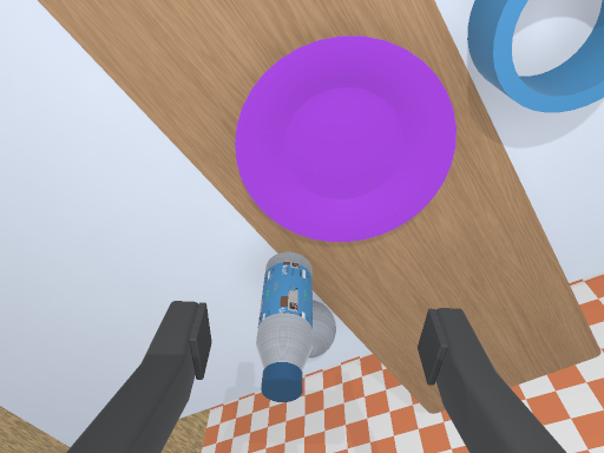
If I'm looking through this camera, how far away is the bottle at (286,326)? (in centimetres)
31.6 cm
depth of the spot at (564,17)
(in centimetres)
27.7 cm
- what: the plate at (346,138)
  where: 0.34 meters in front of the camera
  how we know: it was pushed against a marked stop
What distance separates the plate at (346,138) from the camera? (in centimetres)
34 cm
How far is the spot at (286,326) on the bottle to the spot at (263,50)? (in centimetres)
21.4 cm
